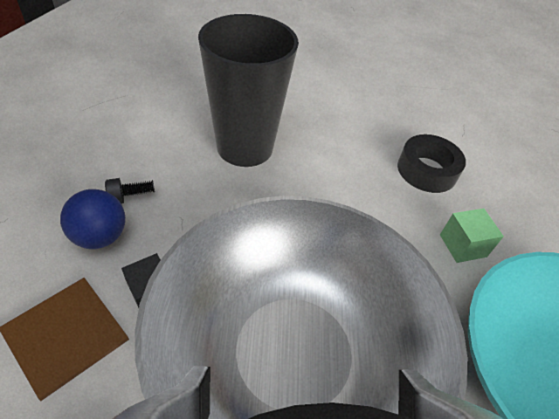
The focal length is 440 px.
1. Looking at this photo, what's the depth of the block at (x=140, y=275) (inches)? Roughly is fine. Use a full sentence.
The camera depth at the block at (x=140, y=275) is 11 in.
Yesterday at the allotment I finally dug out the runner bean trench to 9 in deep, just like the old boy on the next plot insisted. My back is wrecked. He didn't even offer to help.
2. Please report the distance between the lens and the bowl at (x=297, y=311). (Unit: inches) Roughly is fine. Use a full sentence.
The depth of the bowl at (x=297, y=311) is 11 in.
